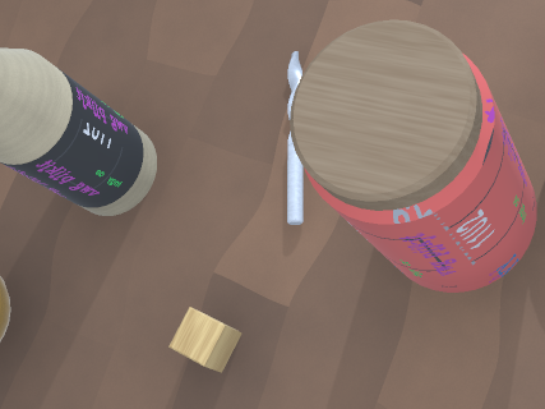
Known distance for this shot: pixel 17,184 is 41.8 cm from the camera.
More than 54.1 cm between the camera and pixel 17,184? no
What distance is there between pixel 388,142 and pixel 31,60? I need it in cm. 13.5 cm
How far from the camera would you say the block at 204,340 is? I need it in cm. 35.1 cm
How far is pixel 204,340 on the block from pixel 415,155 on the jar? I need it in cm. 12.8 cm
